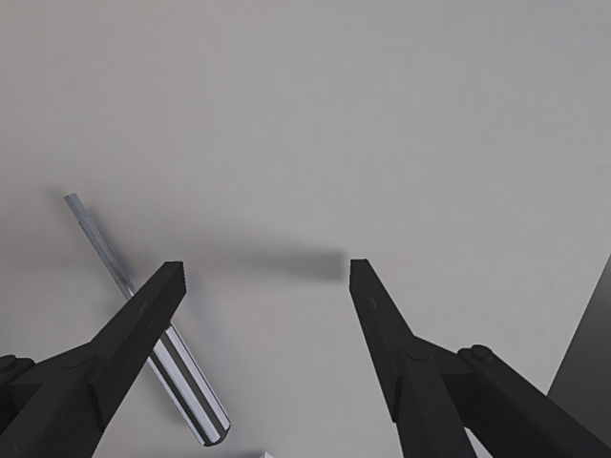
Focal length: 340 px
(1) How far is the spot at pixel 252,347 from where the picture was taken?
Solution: 152 mm
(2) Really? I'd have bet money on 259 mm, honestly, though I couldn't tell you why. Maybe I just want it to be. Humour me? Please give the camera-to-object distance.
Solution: 152 mm
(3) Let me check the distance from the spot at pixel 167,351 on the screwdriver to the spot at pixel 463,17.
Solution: 165 mm
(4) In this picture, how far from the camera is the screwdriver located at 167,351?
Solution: 137 mm
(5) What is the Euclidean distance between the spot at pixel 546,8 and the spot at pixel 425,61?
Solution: 43 mm
